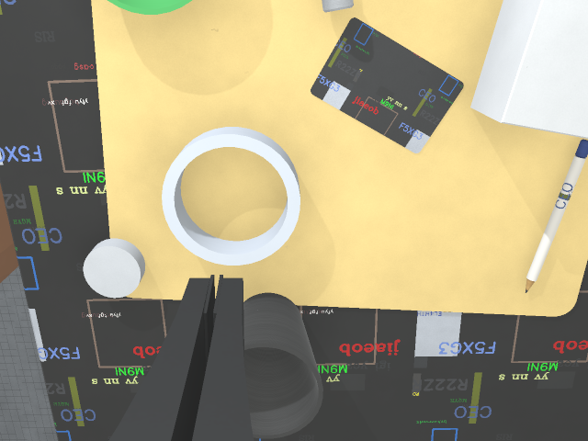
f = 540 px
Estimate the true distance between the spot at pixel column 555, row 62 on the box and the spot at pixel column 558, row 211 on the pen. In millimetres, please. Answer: 122mm
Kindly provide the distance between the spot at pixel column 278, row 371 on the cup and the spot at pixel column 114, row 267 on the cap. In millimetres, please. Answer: 143mm
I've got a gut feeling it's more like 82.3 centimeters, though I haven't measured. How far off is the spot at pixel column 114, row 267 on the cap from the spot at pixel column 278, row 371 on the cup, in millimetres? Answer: 143mm
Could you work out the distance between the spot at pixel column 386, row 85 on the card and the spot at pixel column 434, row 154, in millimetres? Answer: 58mm
